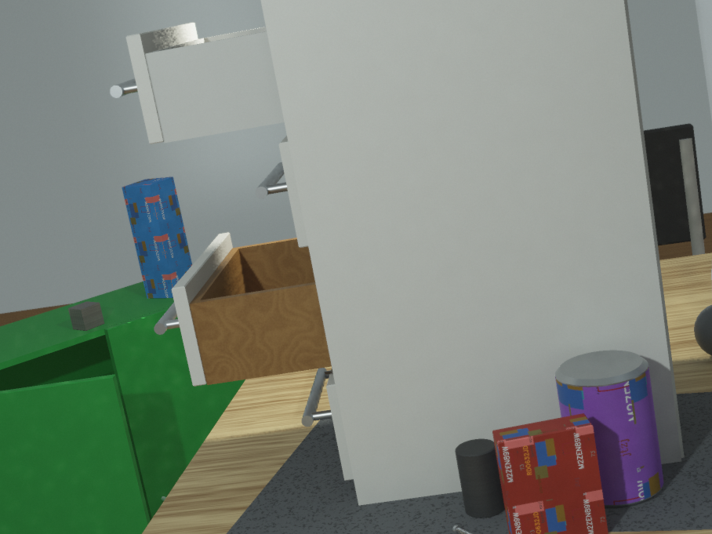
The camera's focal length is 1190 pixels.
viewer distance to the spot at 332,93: 0.952 m
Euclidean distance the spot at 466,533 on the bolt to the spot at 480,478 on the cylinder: 0.047 m
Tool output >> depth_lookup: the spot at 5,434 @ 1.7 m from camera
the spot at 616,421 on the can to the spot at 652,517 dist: 0.074 m
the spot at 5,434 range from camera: 1.7 m
